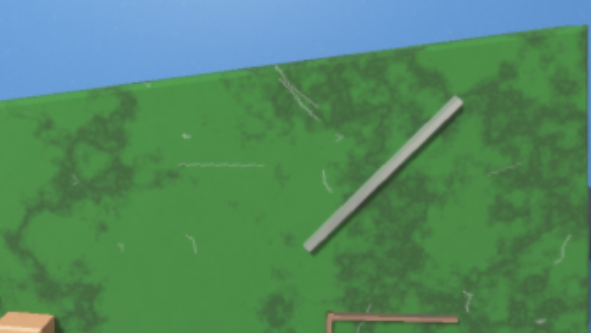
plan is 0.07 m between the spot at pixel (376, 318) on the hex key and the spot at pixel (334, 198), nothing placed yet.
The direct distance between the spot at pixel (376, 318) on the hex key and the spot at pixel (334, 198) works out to 0.06 m.
